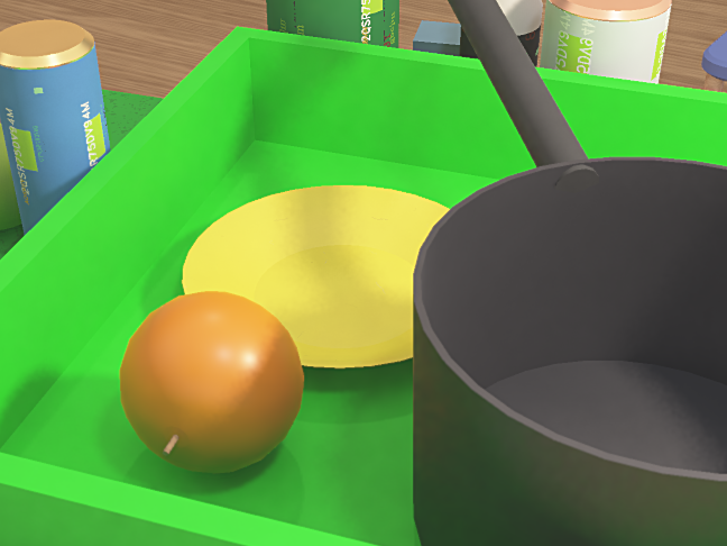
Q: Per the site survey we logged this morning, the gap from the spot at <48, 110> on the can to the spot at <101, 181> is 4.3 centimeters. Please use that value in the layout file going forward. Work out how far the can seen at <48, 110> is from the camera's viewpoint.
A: about 58.4 centimeters
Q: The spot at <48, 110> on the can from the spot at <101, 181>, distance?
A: 4.3 centimeters
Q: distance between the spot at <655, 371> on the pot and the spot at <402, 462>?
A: about 13.7 centimeters
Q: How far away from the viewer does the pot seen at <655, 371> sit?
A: about 56.8 centimeters
